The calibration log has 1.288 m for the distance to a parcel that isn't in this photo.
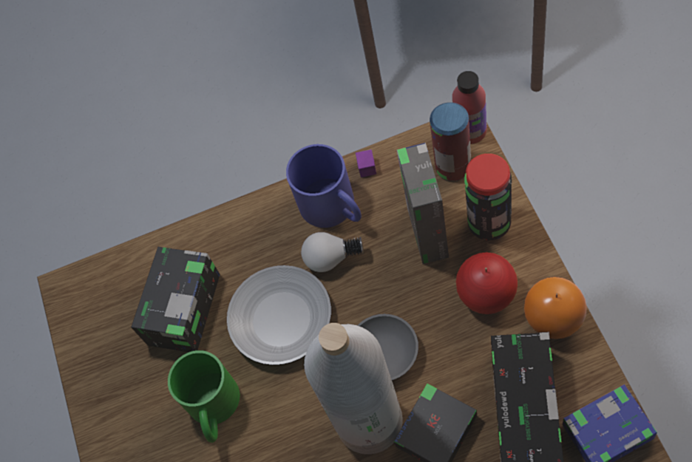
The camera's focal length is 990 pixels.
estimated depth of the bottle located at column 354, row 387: 1.068 m
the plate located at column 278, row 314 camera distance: 1.384 m
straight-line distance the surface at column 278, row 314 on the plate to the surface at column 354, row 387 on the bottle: 0.336 m
